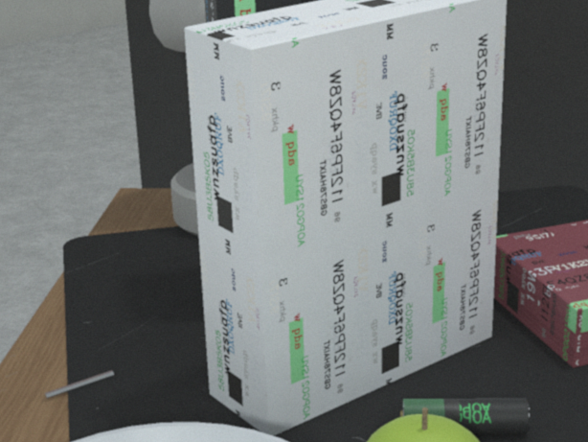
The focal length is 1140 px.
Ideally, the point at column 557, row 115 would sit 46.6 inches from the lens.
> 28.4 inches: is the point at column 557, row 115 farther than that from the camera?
Yes.
